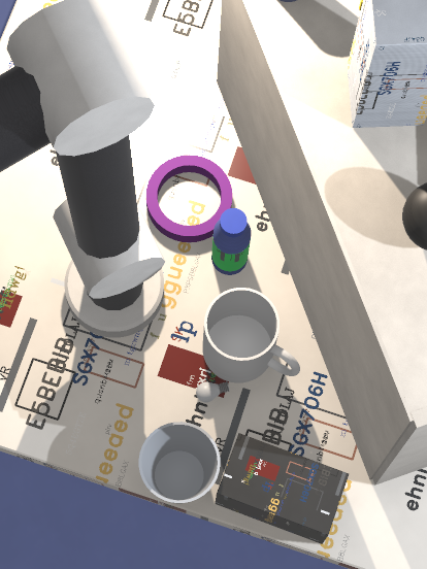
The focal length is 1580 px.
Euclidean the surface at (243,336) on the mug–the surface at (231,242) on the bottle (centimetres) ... 13
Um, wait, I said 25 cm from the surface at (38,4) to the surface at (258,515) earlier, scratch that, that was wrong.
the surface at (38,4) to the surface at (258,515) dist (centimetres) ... 69
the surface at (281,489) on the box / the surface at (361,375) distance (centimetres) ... 17
